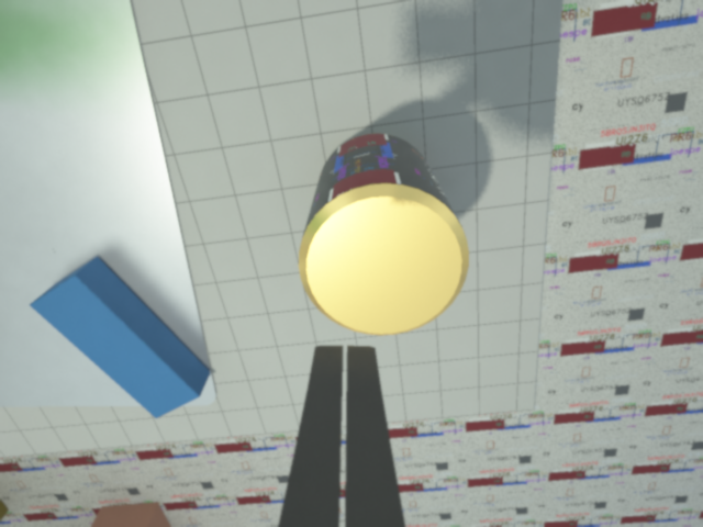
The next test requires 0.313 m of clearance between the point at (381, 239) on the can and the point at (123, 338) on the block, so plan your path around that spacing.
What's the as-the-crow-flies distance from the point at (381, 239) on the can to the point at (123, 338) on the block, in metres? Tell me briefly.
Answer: Somewhere around 0.221 m.
